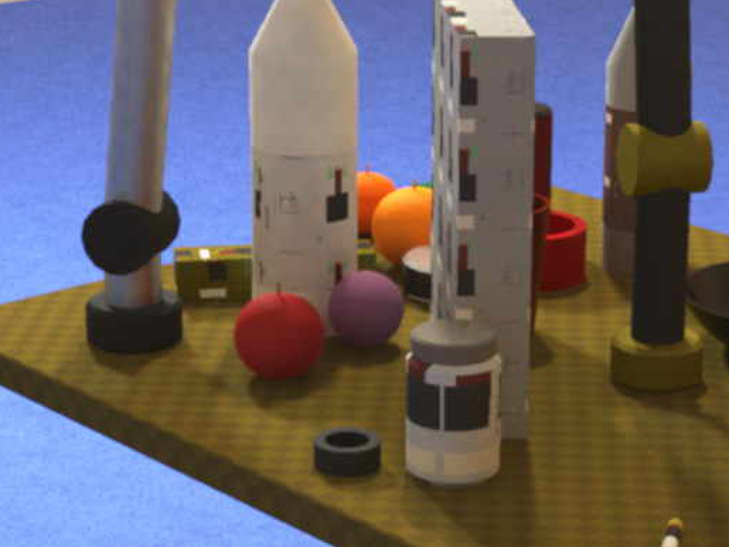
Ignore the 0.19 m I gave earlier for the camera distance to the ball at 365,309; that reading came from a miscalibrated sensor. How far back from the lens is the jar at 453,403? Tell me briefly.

1.56 m from the camera.

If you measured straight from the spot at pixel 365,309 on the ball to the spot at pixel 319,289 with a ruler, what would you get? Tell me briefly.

approx 0.06 m

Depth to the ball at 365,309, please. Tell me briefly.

Approximately 1.83 m.

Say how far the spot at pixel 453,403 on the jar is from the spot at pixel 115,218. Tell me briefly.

About 0.39 m apart.

